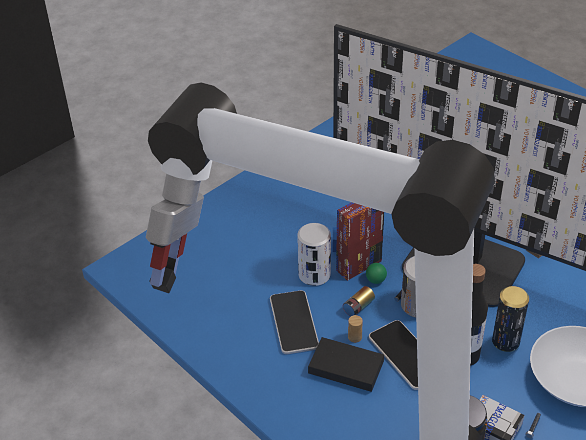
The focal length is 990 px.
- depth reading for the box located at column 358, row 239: 1.97 metres
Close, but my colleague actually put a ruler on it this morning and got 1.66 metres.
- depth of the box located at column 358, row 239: 1.66 metres
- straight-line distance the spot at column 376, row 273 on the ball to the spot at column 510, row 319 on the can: 0.25 metres
